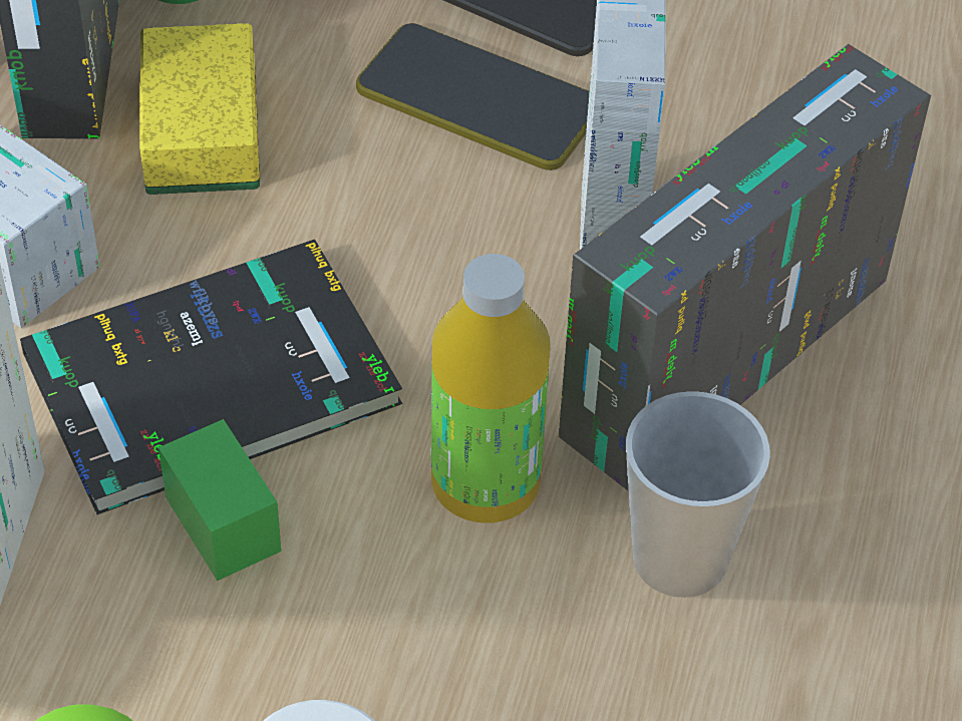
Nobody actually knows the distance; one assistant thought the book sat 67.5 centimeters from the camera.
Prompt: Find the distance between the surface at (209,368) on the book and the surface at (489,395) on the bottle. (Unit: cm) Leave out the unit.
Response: 20.4

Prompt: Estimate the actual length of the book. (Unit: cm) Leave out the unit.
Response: 18.3

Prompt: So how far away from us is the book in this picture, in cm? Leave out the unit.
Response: 127.1

